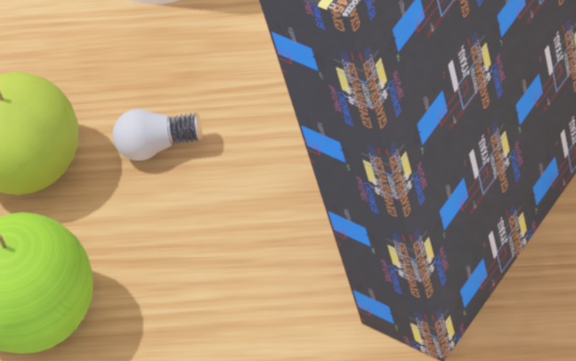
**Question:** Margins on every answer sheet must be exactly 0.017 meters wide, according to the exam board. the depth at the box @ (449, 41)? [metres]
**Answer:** Approximately 1.26 meters.

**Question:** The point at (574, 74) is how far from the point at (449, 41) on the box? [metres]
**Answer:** Approximately 0.16 meters.

